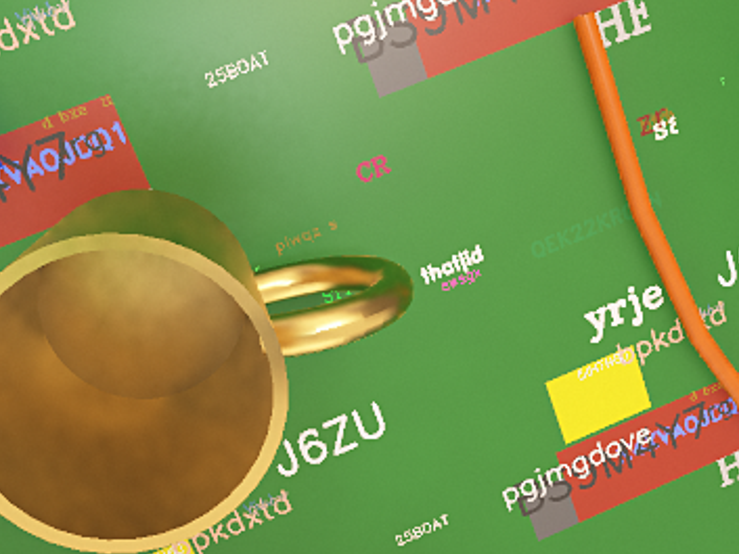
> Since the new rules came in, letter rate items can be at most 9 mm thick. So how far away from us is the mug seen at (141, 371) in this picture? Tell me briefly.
Maybe 273 mm.
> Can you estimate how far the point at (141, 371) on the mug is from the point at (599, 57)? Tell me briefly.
roughly 167 mm
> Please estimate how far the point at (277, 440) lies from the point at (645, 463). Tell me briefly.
Close to 176 mm.
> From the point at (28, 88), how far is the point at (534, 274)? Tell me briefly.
It's about 161 mm.
